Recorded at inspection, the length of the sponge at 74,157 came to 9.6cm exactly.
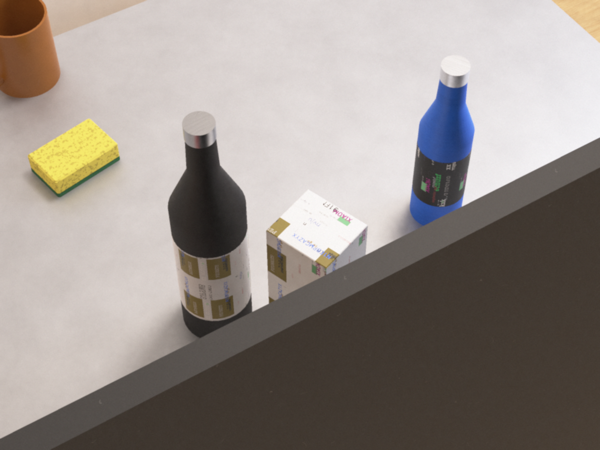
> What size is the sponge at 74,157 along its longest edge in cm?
9.6 cm.
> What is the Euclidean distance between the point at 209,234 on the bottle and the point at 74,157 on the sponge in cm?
33.8 cm.
